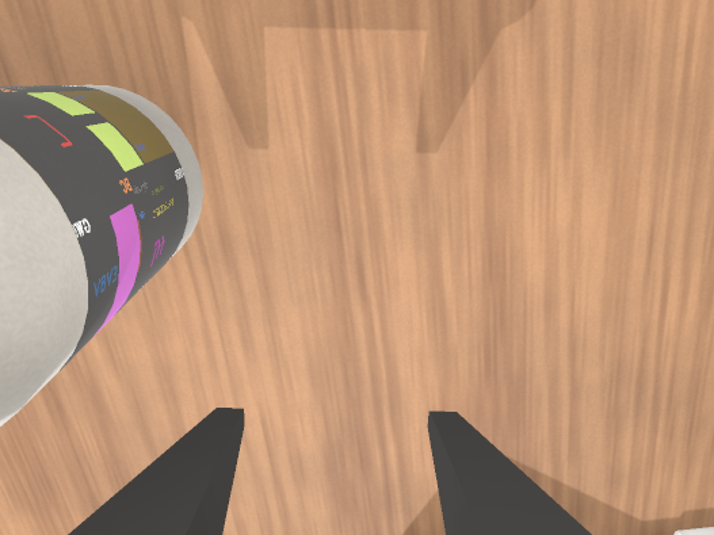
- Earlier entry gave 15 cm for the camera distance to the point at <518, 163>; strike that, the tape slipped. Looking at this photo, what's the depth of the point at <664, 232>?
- 15.6 cm
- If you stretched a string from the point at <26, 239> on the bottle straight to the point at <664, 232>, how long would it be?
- 16.2 cm
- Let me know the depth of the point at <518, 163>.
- 14.8 cm
